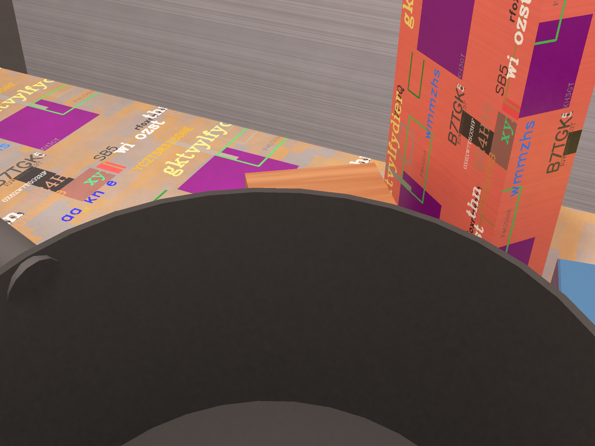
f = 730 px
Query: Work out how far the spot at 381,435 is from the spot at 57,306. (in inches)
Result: 5.9 in
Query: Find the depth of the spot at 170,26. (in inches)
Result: 30 in
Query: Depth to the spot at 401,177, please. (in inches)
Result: 15.6 in
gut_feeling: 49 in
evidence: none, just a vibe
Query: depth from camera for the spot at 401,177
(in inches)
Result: 15.6 in
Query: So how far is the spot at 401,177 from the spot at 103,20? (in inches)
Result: 20.4 in
